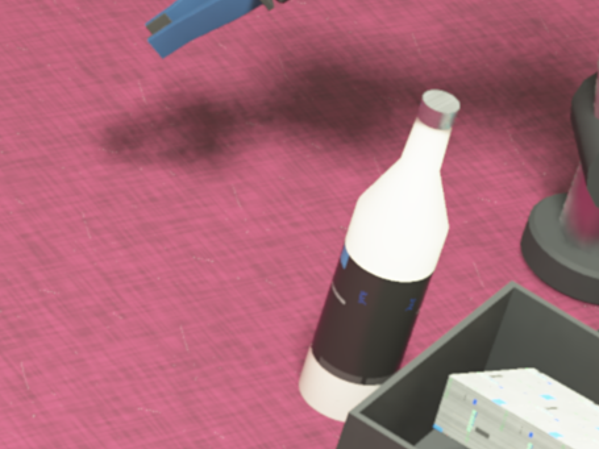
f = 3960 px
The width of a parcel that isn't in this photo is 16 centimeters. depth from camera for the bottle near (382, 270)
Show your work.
True size ≈ 7.5 cm
Endpoints: (345, 240), (433, 270)
Apparent size = √((433 - 345)² + (270 - 240)²) = 93 px
Distance from the camera = focal length · true size / apparent size = 3960 · 7.5 / 93 = 319.4 cm
